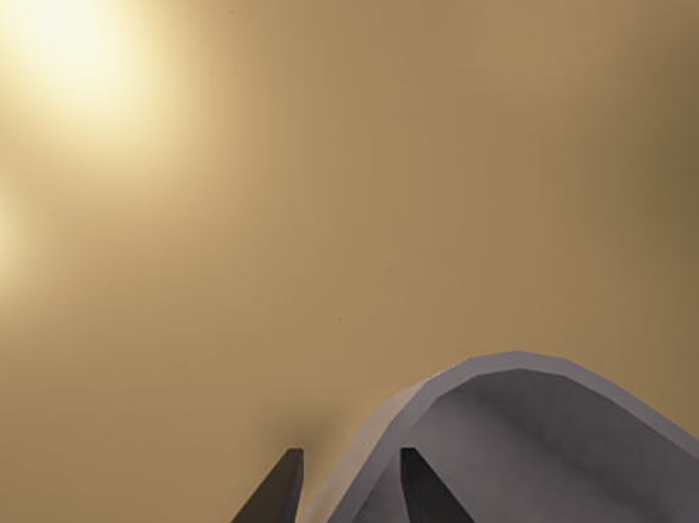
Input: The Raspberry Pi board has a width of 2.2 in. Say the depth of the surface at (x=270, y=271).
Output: 7.1 in from the camera.
